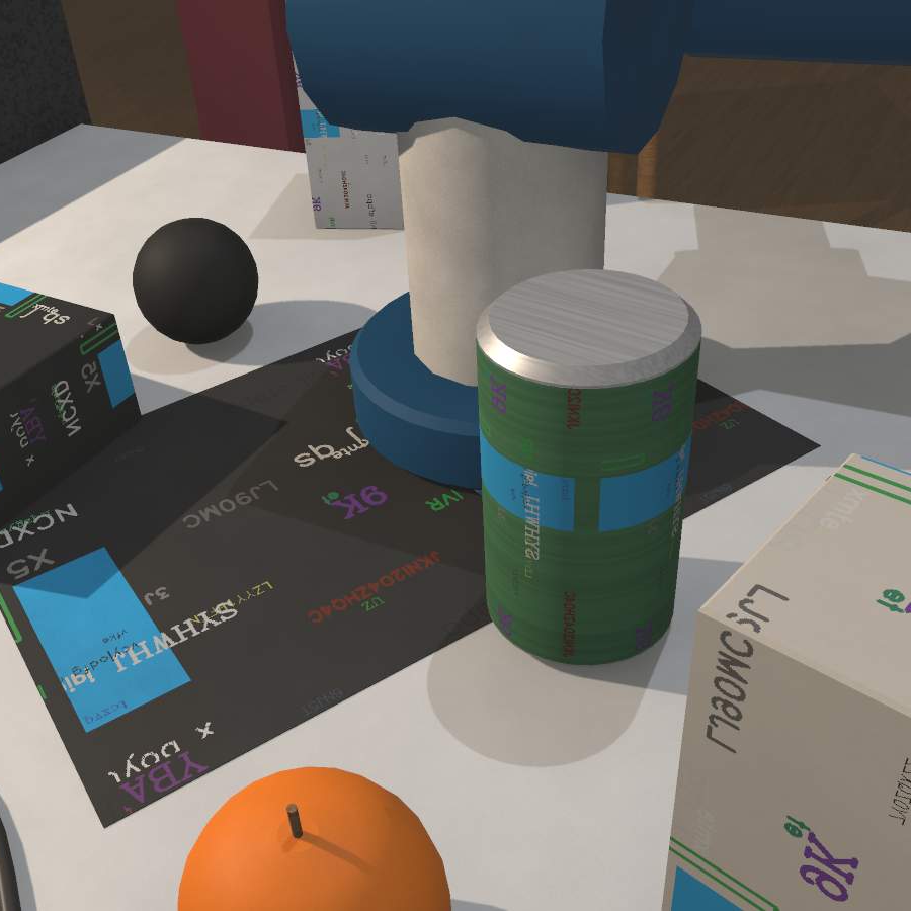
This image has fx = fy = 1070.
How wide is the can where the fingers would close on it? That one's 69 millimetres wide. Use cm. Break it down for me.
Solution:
True size ≈ 6.9 cm, as given
No estimate is needed, so the answer is 6.9 cm.
